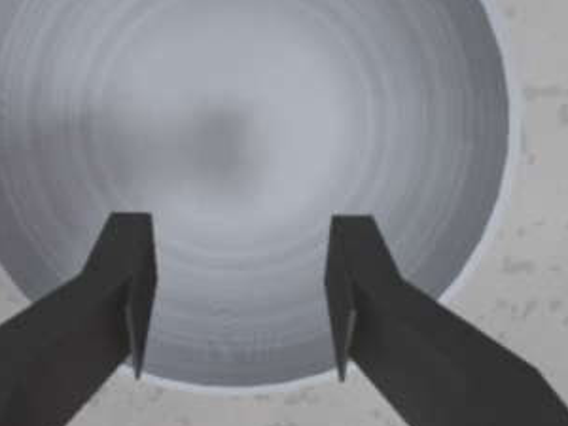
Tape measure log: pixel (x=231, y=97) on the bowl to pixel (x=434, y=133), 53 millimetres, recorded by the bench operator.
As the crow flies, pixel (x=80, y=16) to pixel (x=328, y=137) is 71 millimetres.
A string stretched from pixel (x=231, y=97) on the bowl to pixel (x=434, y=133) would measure 53 millimetres.
